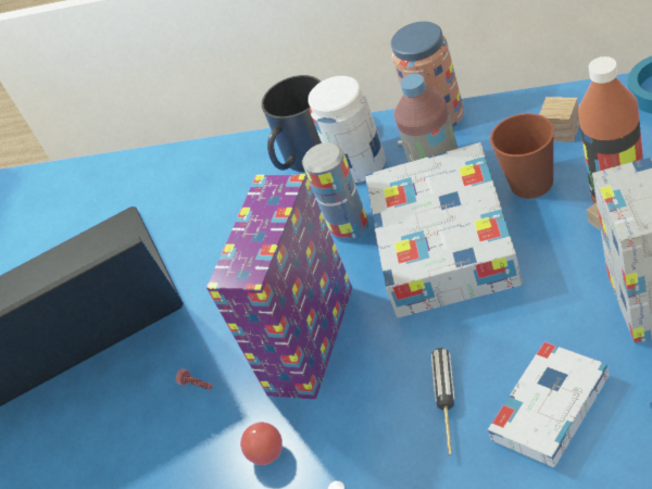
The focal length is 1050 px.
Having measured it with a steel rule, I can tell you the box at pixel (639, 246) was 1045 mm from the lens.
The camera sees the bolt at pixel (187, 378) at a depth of 1290 mm.
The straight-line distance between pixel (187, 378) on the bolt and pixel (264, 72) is 640 mm.
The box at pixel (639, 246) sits 1045 mm from the camera.
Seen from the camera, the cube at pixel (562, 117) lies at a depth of 1371 mm.
